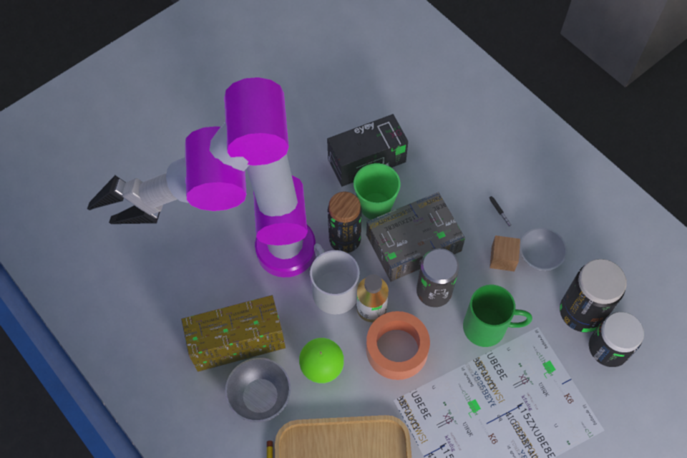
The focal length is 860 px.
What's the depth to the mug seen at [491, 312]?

157 cm

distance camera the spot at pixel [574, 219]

166 cm

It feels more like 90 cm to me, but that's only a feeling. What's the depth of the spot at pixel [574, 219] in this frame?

166 cm

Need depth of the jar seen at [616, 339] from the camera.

145 cm

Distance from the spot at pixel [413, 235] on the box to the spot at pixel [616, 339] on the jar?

40 cm

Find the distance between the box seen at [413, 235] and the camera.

158 cm

